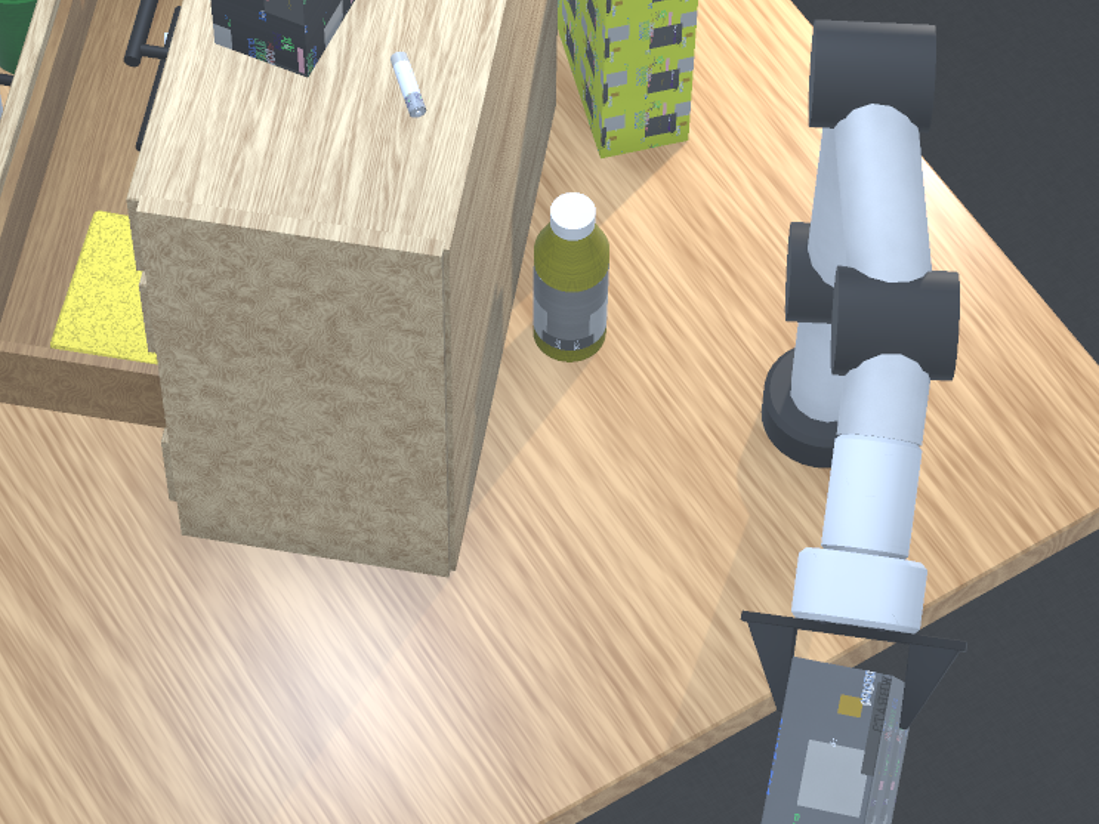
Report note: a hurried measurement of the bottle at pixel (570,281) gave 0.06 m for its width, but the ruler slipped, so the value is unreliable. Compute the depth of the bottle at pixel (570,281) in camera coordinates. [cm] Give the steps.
True size ≈ 4.9 cm
Endpoints: (535, 276), (607, 278)
Size in the image = √((607 - 535)² + (278 - 276)²) = 72 px
Focal length ≈ 3810 px
Depth = focal length × true size / size in the image = 3810 × 4.9 / 72 = 259.3 cm
